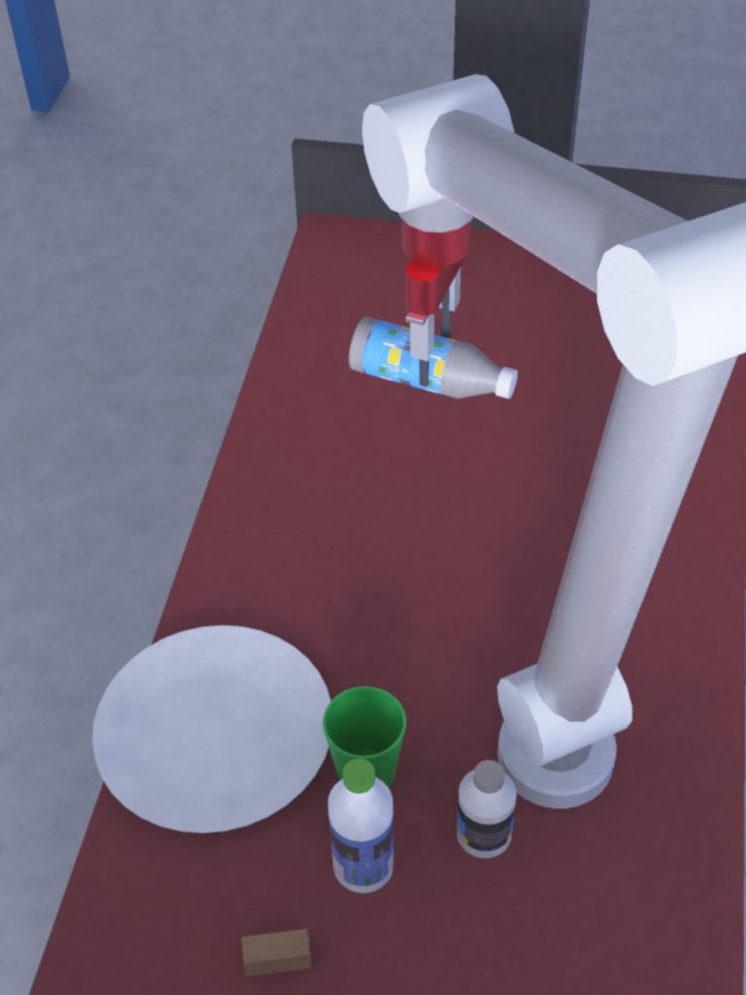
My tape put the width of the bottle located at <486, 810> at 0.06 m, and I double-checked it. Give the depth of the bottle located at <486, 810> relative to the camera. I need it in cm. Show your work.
Actual size ≈ 6.0 cm (as stated)
Edges: (458, 806), (514, 811)
Size in pixels = √((514 - 458)² + (811 - 806)²) = 56 px
Focal length ≈ 1370 px
Distance from the camera = focal length · actual size / size in pixels = 1370 · 6.0 / 56 = 146.8 cm
